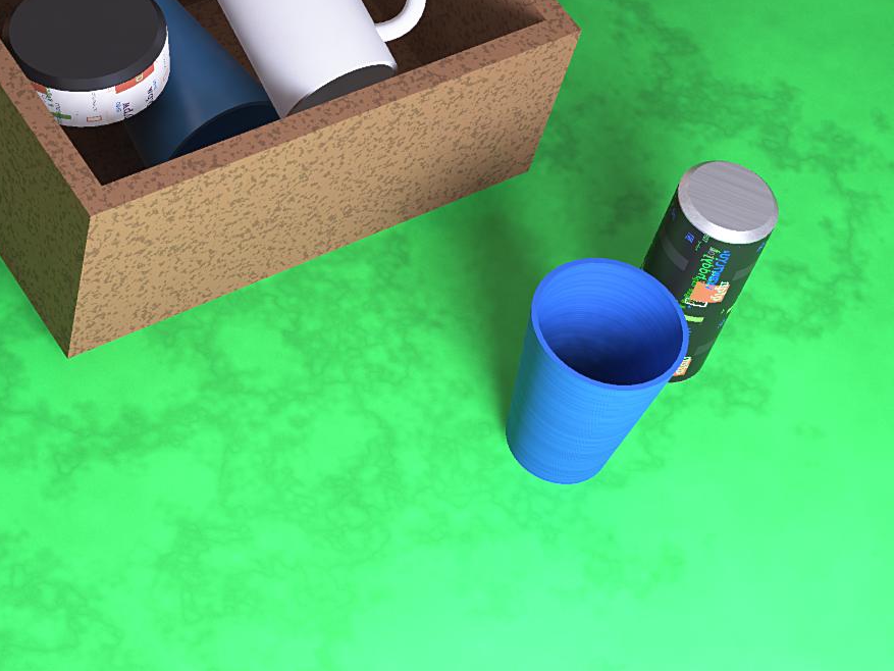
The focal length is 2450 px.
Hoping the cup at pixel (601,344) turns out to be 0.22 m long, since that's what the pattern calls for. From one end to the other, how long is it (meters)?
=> 0.12
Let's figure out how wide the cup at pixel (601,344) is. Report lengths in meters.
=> 0.07
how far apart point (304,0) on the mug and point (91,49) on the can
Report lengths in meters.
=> 0.11
